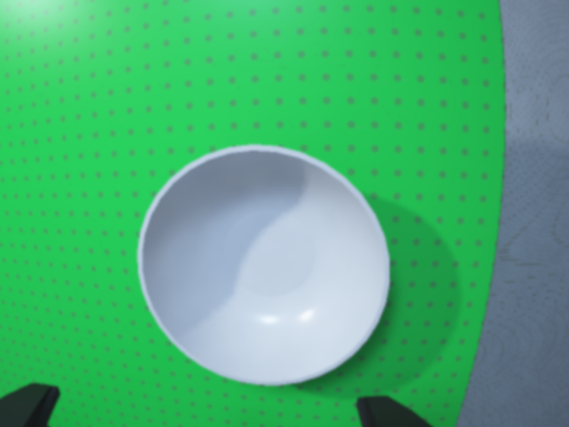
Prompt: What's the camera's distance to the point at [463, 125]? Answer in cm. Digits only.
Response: 25.4

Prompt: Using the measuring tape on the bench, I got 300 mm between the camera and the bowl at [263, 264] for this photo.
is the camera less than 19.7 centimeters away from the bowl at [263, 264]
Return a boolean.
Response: false

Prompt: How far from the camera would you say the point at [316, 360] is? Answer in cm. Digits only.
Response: 27.1

